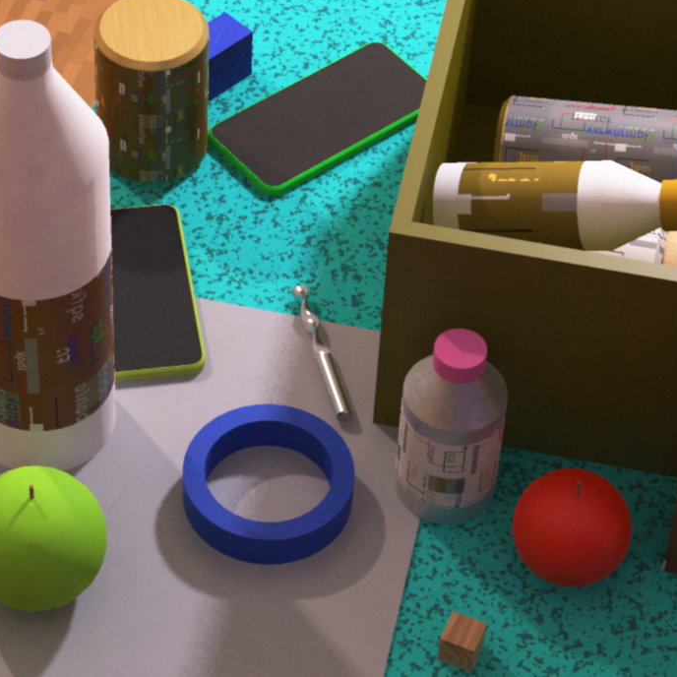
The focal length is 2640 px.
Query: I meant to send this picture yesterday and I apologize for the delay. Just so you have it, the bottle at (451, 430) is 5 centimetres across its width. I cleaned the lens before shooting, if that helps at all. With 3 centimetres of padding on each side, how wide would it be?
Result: 11 centimetres
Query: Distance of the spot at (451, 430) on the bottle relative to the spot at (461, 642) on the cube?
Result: 10 centimetres
